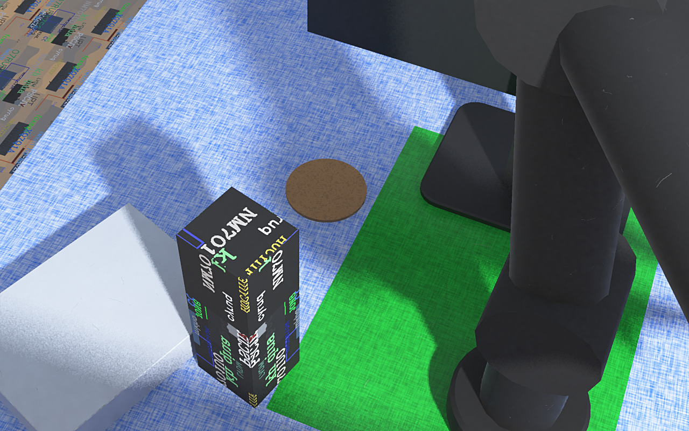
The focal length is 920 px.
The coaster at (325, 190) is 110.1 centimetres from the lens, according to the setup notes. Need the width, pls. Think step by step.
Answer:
Depth = 110.1 cm (given)
Endpoints: (286, 190), (366, 190)
Size in pixels = 366 - 286 = 80 px
True size = depth × size in pixels / focal length = 110.1 × 80 / 920 = 9.6 cm
